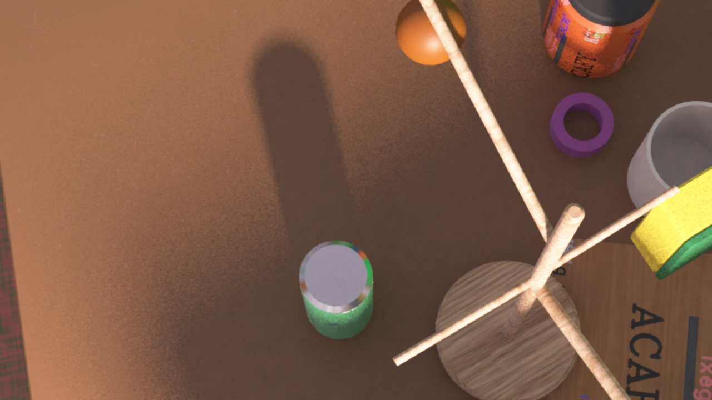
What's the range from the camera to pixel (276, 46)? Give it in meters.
1.275 m.
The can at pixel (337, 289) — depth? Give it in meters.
1.09 m.
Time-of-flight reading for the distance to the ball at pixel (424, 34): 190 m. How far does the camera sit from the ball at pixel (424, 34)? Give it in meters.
Roughly 0.868 m. The 190 m figure must have the wrong number or unit.
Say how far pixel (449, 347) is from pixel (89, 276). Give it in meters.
0.295 m.
